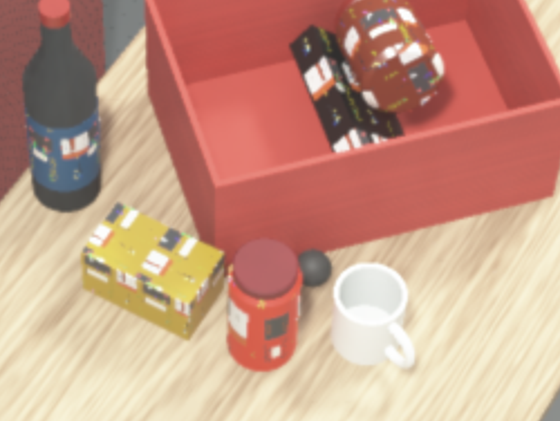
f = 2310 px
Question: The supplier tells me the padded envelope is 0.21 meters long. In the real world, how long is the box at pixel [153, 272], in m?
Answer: 0.14 meters.

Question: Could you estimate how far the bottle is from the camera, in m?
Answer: 2.33 meters.

